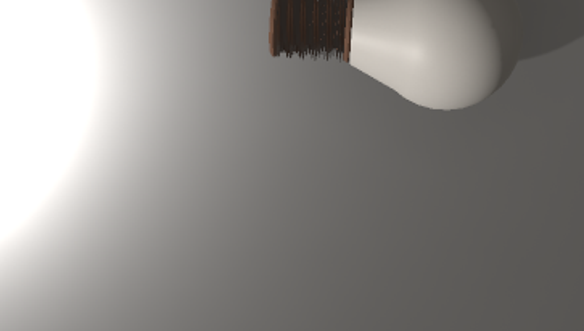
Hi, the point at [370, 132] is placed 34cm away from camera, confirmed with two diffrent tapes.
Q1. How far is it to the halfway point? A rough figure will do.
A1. That would be 17cm.

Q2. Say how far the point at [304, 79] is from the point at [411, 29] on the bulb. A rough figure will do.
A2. I get 7cm.

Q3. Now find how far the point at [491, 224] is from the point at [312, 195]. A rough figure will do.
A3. 7cm

